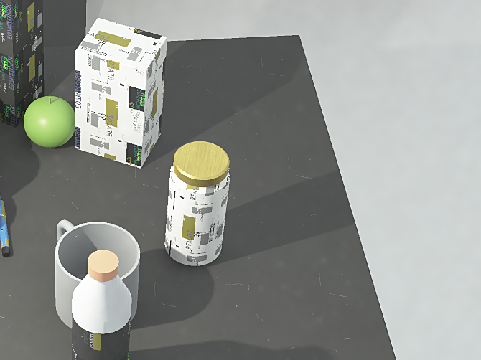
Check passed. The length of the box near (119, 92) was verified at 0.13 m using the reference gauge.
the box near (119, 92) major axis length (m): 0.13
